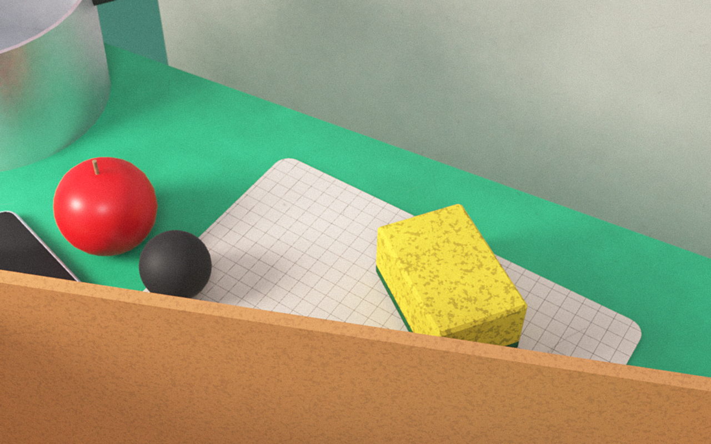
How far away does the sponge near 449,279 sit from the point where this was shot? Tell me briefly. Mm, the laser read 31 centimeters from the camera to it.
31 centimeters.

